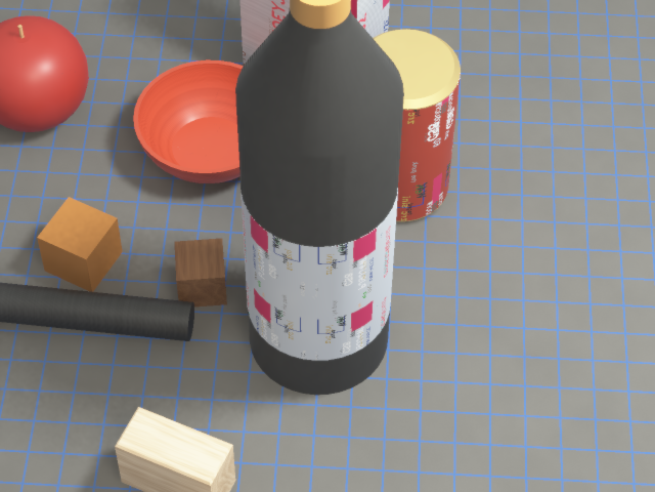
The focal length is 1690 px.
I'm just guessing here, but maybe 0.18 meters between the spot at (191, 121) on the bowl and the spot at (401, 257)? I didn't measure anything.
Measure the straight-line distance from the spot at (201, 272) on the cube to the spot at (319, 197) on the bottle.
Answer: 0.197 meters or so.
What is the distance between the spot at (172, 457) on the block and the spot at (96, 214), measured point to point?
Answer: My estimate is 0.19 meters.
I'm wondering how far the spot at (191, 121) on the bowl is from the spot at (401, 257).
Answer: I get 0.181 meters.
